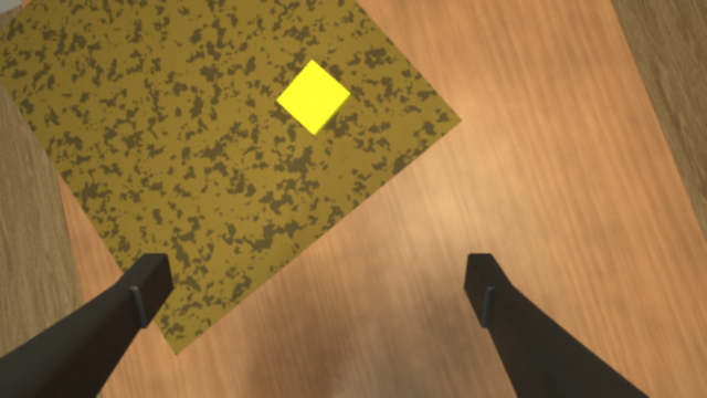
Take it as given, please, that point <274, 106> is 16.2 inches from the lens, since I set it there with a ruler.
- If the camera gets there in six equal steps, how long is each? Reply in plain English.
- It works out to 2.7 inches.
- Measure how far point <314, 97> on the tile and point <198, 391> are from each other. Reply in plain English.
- Straight line: 12.6 inches.
